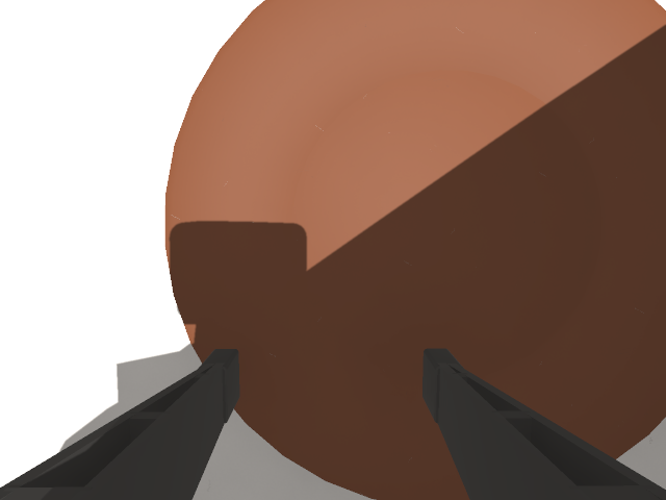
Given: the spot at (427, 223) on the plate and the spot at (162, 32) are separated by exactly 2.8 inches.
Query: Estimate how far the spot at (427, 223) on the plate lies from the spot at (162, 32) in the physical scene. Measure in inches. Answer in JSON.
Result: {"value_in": 2.8}
